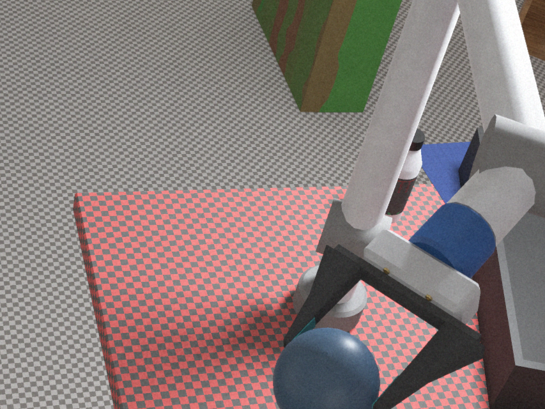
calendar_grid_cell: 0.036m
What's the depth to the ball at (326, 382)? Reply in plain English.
Looks like 0.629m.
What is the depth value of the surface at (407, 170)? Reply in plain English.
Depth: 1.256m.
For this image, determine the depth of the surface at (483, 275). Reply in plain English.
1.231m from the camera.
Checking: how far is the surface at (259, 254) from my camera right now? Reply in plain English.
It's 1.223m away.
